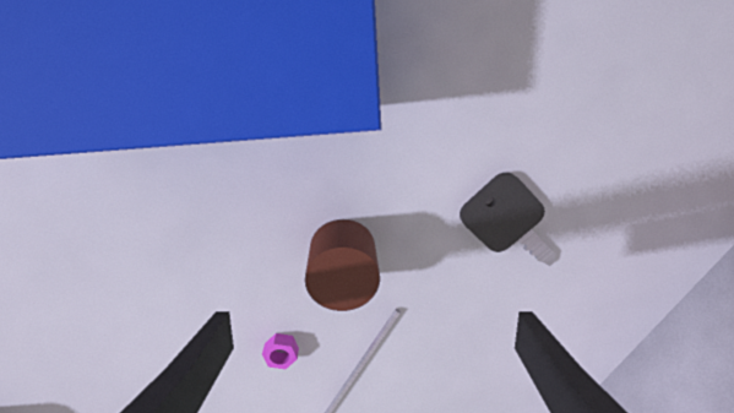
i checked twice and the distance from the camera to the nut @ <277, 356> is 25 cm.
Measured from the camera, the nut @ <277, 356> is 25 cm away.
